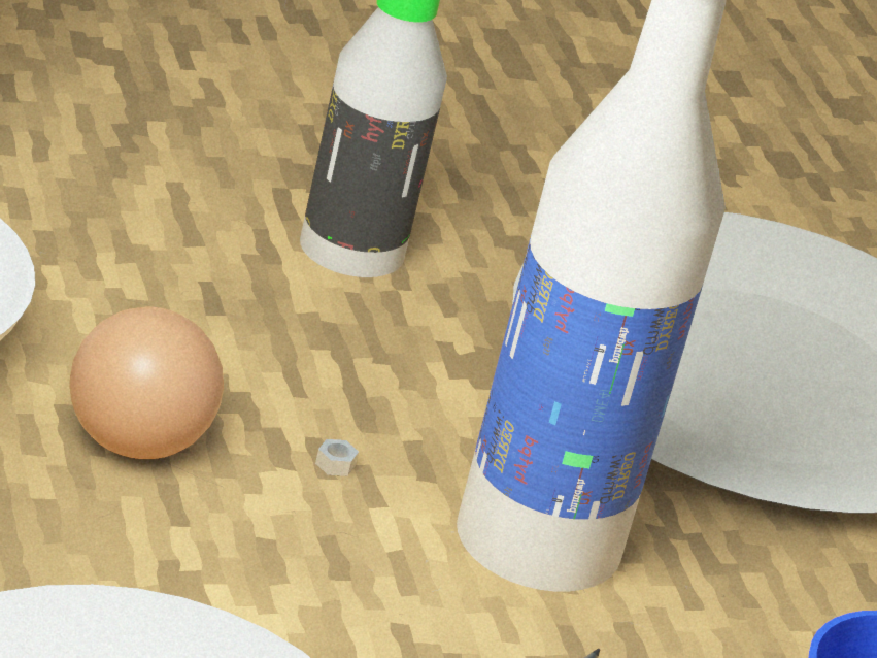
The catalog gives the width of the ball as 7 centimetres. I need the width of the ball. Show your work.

Physical size = 7.0 cm, as given
So the width is 7.0 cm.
